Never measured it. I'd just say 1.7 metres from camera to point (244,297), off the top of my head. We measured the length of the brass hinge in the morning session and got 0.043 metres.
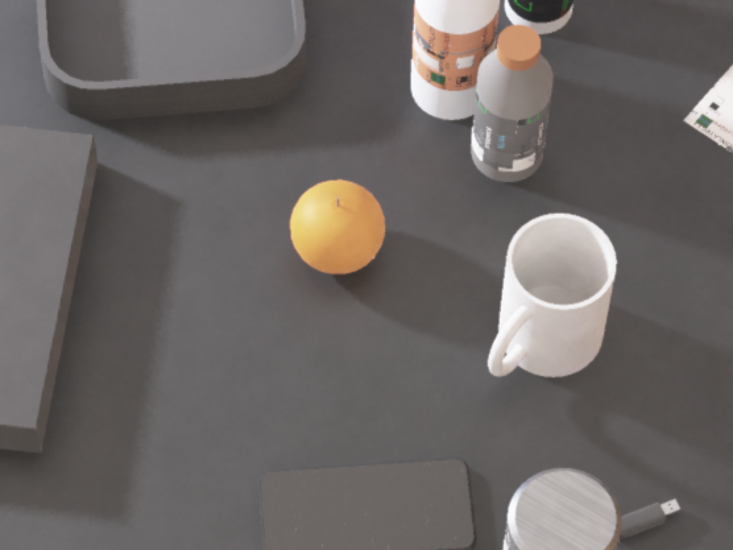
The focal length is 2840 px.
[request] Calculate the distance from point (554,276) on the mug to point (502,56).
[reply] Approx. 0.17 metres.
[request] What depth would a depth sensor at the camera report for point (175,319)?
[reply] Approx. 2.03 metres.
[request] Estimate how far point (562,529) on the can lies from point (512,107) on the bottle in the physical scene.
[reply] Approx. 0.33 metres.
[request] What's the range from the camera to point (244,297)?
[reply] Approx. 2.04 metres.
